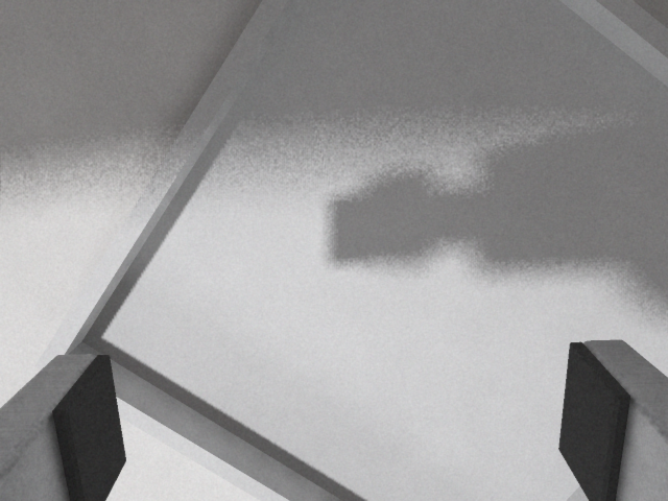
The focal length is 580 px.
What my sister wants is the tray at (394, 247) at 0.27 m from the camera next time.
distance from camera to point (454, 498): 0.212 m
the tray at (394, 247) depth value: 0.189 m
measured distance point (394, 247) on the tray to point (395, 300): 0.018 m
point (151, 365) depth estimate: 0.2 m
